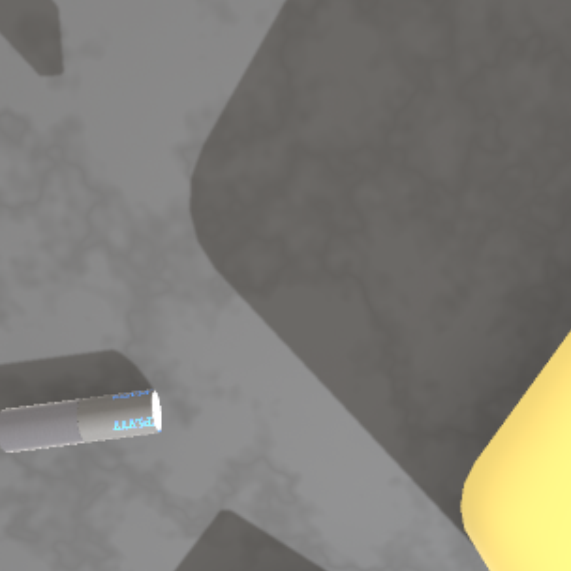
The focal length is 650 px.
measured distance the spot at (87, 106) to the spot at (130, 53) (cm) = 2
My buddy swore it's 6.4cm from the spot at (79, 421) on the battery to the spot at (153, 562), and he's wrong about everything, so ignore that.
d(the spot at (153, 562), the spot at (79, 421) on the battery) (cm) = 6.3
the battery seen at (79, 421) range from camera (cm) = 20.2
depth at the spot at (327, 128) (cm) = 20.6
